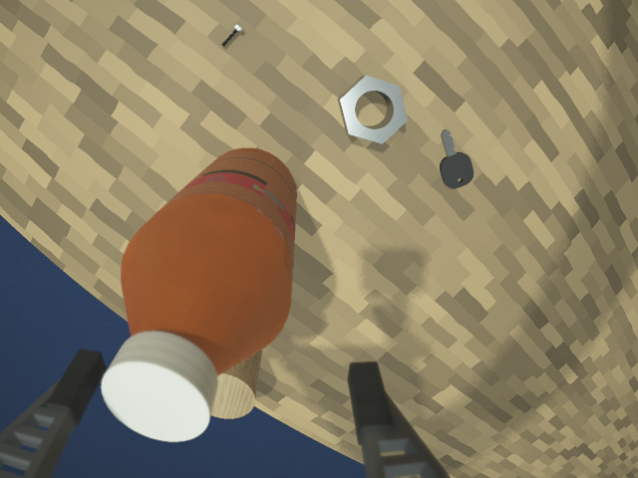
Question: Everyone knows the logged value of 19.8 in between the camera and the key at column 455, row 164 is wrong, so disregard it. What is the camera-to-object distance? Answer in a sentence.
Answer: It's roughly 10.4 in from the lens.

